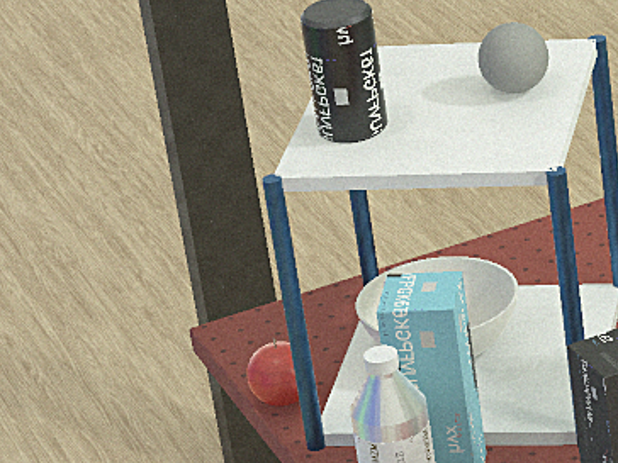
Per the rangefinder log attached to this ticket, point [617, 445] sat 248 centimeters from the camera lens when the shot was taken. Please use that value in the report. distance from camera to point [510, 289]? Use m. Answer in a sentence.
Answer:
The camera is separated from point [510, 289] by 2.92 m.
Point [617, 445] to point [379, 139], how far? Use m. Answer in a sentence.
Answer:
Going straight from point [617, 445] to point [379, 139] covers 0.42 m.
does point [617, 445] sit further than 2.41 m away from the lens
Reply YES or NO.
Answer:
YES
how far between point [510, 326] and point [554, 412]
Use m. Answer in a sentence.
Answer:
The distance from point [510, 326] to point [554, 412] is 0.19 m.
